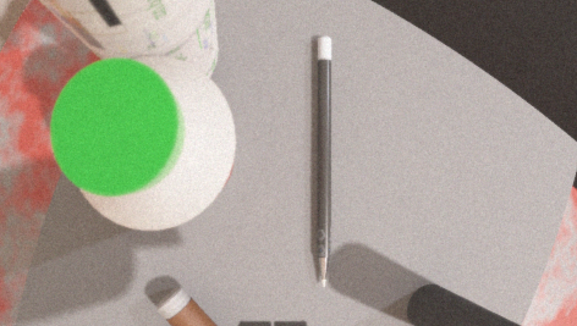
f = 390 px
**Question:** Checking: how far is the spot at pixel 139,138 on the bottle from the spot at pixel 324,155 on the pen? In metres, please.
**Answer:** 0.135 meters.

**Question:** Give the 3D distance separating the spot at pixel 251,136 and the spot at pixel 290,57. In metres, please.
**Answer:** 0.049 meters.

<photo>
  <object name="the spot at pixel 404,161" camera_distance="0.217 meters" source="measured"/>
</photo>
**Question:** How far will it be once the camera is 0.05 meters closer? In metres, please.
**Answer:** 0.167 meters.

